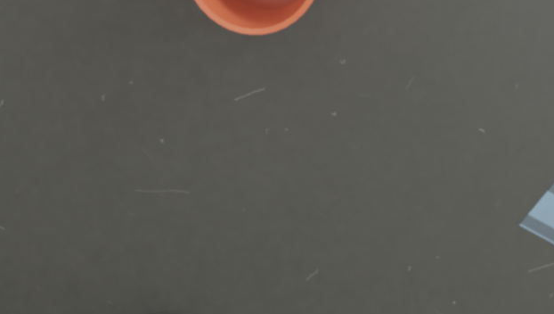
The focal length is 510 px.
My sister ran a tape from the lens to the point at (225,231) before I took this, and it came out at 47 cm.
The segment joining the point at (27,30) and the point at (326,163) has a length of 26.1 cm.
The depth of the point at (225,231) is 47 cm.
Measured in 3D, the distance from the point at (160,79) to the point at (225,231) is 14.8 cm.
